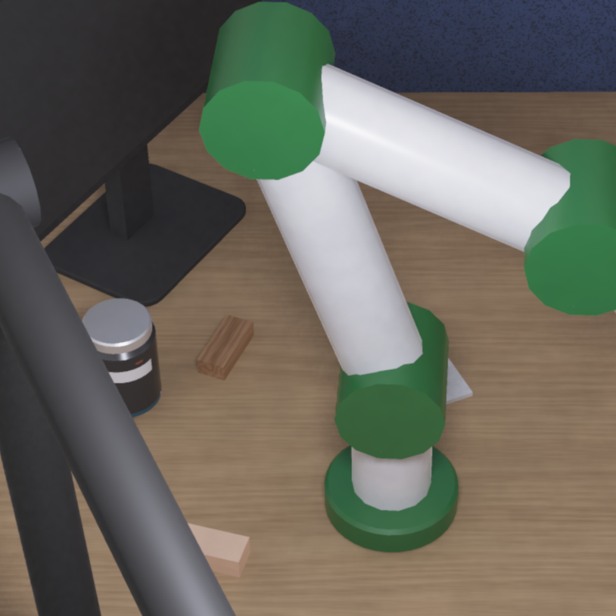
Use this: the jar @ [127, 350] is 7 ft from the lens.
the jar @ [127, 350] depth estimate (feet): 7
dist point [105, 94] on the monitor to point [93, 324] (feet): 1
